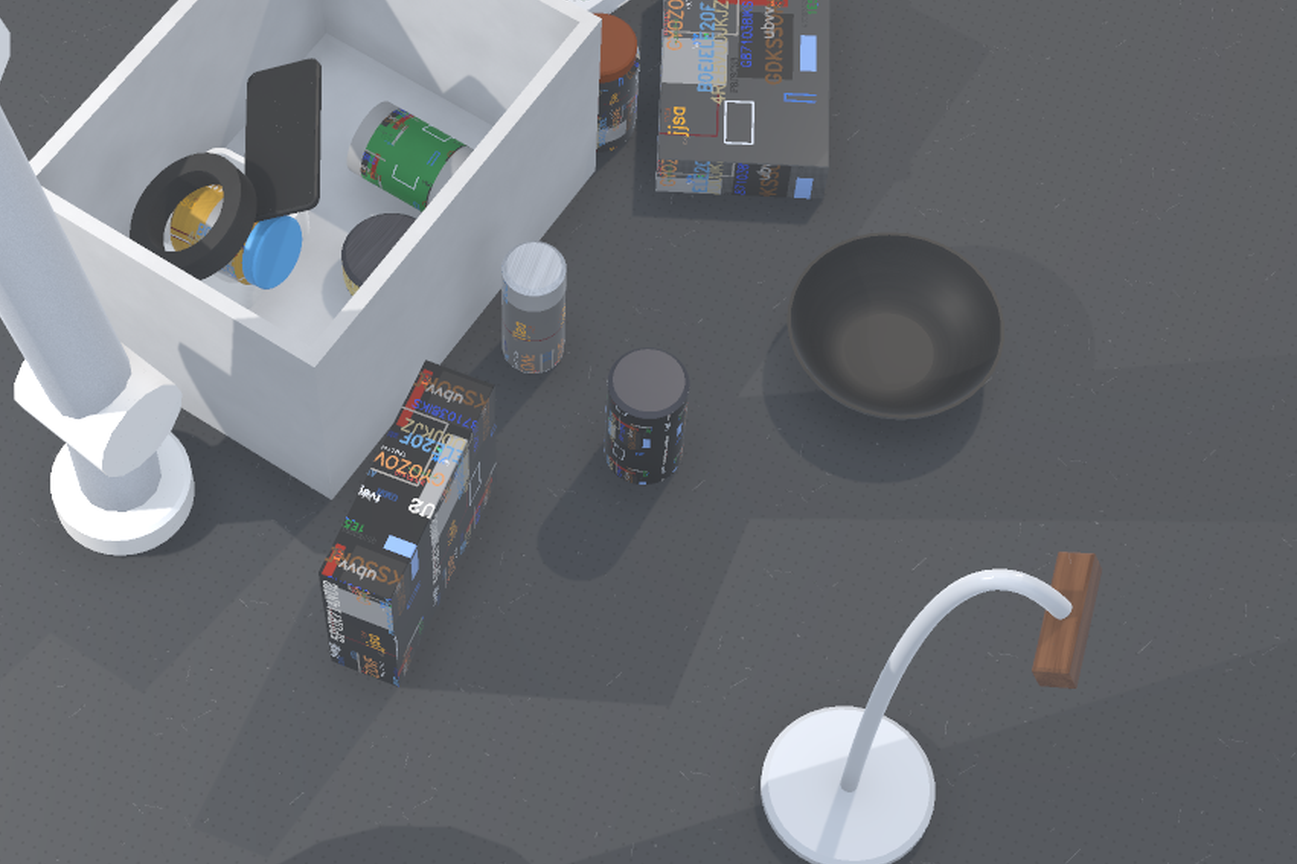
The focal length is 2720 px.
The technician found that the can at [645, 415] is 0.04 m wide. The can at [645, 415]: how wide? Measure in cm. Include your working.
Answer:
Physical size ≈ 4.0 cm (your figure)
There's nothing to calculate: the width is 4.0 cm.
